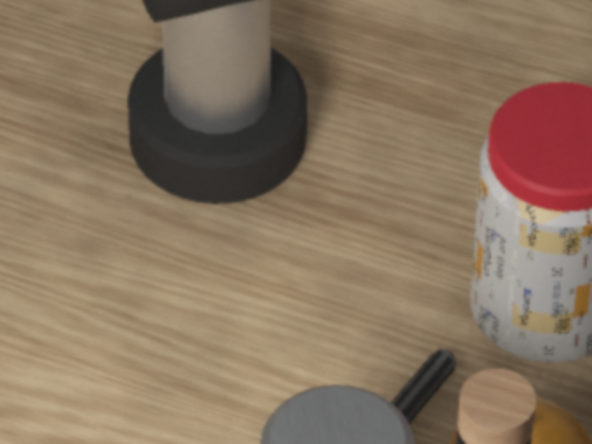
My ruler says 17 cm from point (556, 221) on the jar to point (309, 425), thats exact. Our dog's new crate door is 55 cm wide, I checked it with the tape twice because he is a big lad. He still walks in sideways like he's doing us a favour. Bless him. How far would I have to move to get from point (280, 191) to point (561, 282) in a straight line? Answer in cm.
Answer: 18
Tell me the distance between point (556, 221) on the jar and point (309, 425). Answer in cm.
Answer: 17
